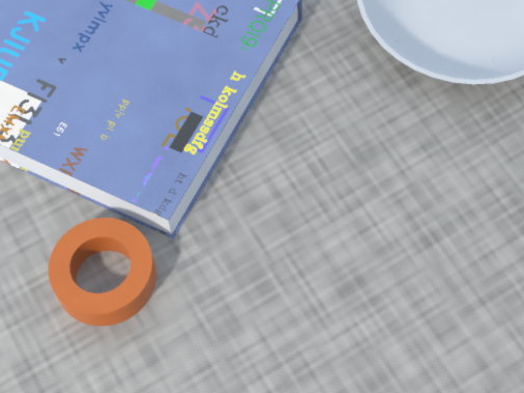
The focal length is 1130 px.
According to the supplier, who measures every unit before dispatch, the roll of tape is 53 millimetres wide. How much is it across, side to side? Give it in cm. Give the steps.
Real span ~ 5.3 cm (given)
There's nothing to calculate: the width is 5.3 cm.
